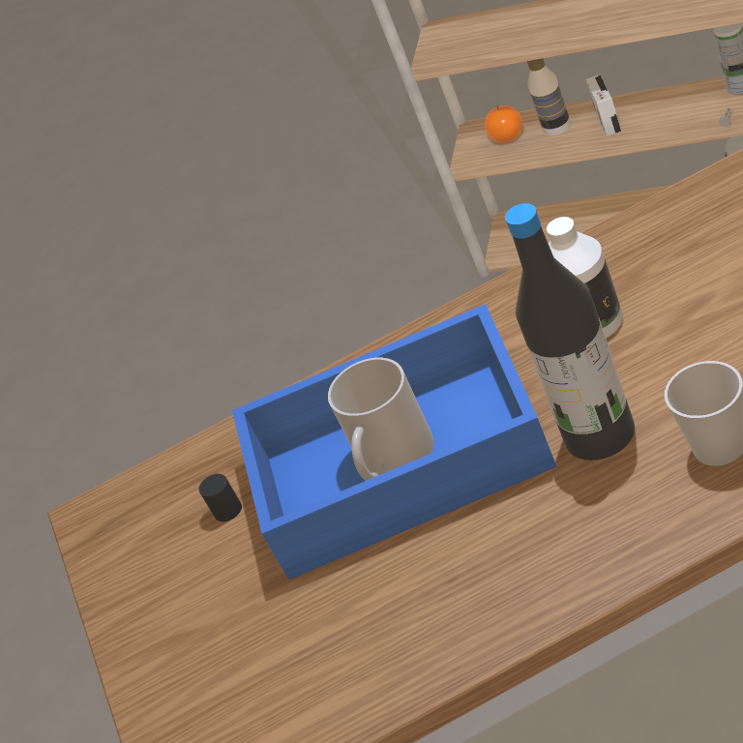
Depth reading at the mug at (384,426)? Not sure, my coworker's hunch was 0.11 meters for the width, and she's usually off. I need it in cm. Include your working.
Actual size: about 8.1 cm
Endpoints: (343, 429), (415, 398)
Size in the image = sqrt((415 - 343)^2 + (429 - 398)^2) = 78 px
Focal length: about 1710 px
Depth = focal length * actual size / size in the image = 1710 * 8.1 / 78 = 177.6 cm
